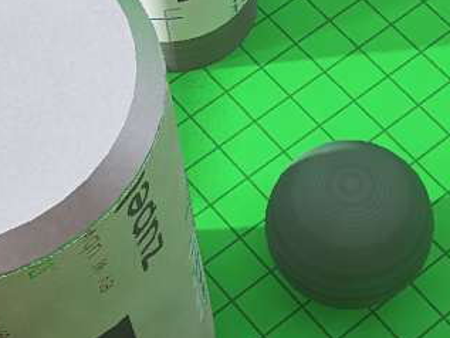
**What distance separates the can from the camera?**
That's 7in.

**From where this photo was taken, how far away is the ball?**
10.7in from the camera.

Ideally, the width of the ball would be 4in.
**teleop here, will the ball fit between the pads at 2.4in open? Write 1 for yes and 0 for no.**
1

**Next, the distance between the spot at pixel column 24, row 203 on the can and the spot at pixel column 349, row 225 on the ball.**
It's about 4.1in.

